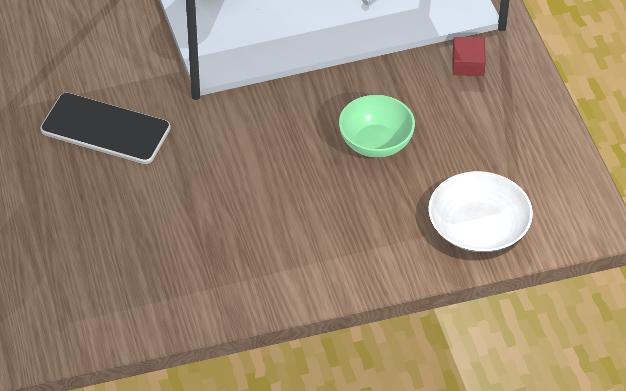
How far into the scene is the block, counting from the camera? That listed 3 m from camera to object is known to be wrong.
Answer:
2.58 m
